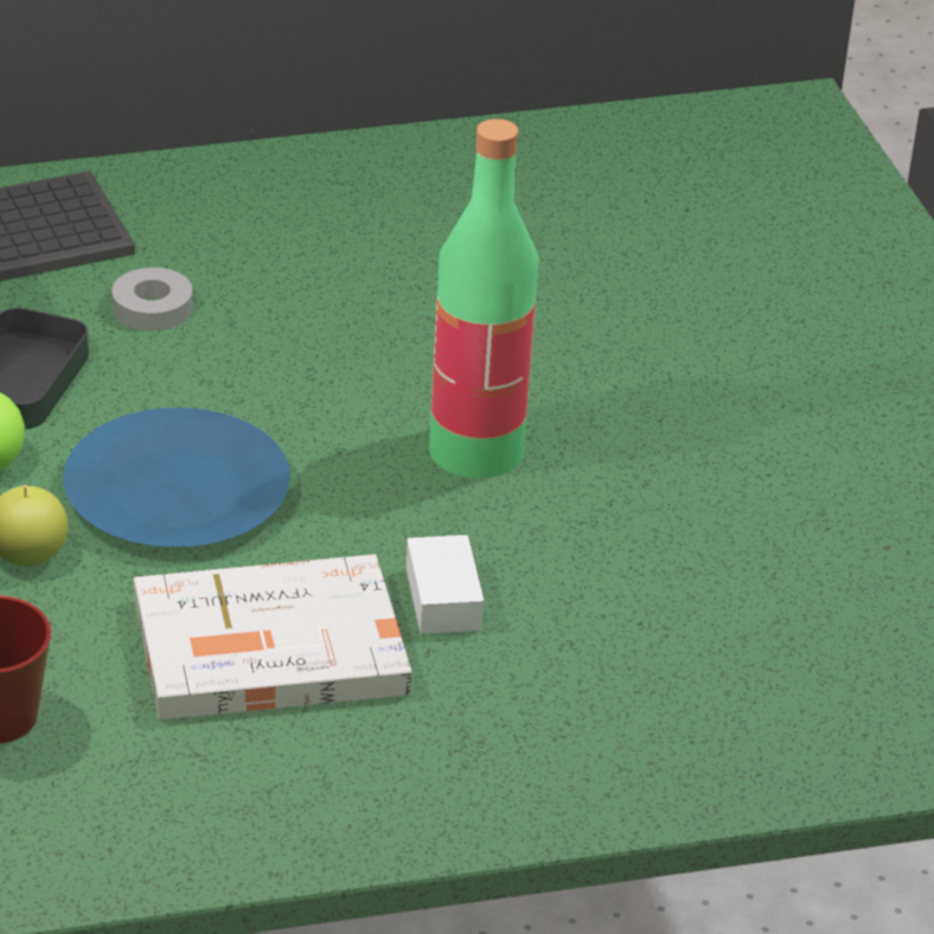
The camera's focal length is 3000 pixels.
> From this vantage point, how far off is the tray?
Around 254 cm
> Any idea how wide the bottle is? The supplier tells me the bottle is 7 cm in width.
7 cm
